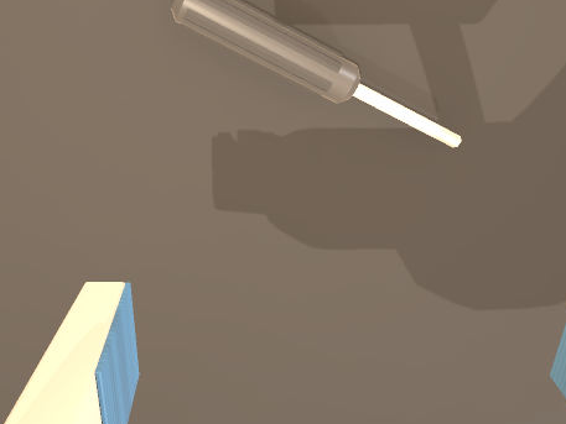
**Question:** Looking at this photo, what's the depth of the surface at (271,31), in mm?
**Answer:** 191 millimeters

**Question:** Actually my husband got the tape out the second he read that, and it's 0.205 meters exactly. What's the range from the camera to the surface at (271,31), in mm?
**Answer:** 205 millimeters

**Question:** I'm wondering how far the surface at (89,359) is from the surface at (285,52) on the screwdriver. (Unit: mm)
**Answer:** 153 millimeters

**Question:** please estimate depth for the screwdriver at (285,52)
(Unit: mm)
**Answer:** 208 millimeters

